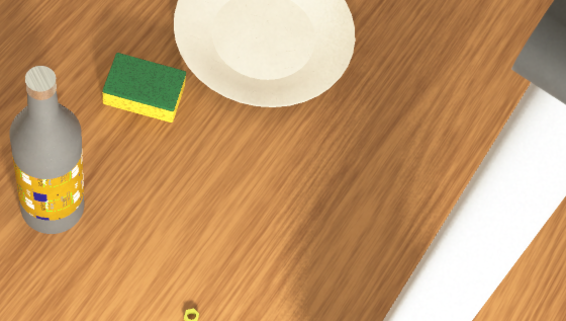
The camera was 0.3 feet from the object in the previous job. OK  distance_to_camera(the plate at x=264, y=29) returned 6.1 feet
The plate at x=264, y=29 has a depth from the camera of 6.1 feet.
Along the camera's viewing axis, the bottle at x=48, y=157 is 4.8 feet out.
